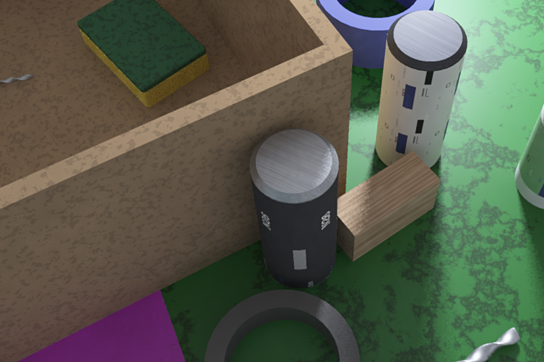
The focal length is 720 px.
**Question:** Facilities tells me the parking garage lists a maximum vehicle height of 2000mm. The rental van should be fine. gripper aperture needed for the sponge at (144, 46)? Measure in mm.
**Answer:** 70mm

